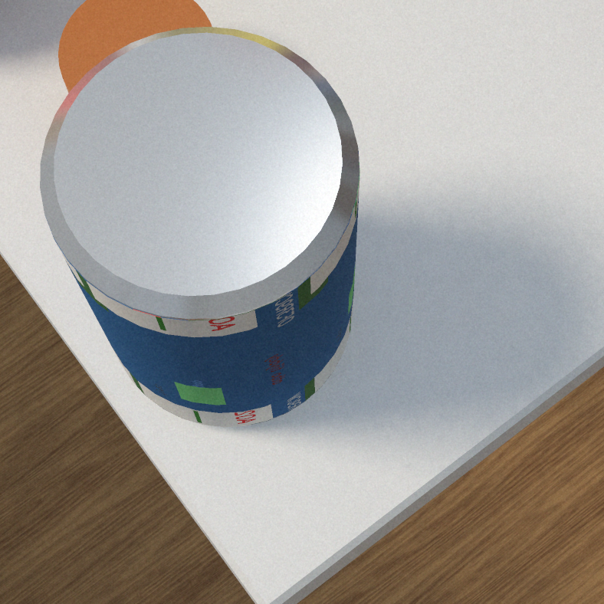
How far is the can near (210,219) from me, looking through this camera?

11.6 inches.

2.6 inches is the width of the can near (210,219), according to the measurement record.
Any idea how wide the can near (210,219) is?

2.6 inches.

